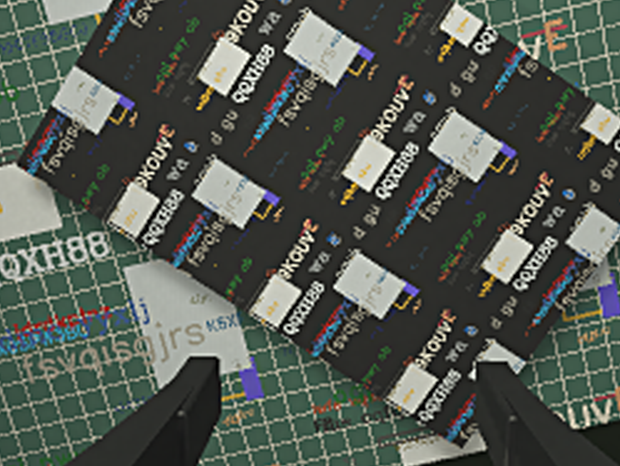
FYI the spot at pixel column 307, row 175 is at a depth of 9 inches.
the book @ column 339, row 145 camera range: 9 inches.
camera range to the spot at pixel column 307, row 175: 9 inches.
